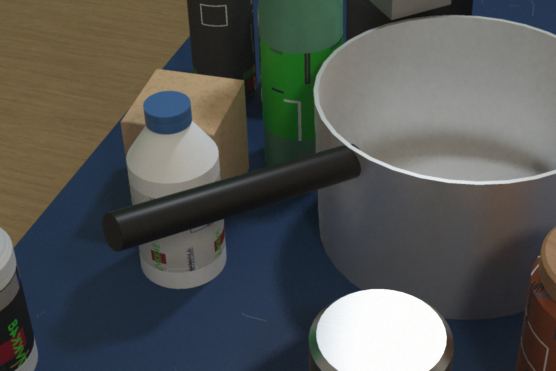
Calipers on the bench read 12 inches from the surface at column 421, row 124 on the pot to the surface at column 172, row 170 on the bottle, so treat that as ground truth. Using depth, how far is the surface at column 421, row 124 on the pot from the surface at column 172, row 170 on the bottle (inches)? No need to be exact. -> 12 inches.
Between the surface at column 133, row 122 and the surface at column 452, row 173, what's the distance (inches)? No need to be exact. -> 12 inches.
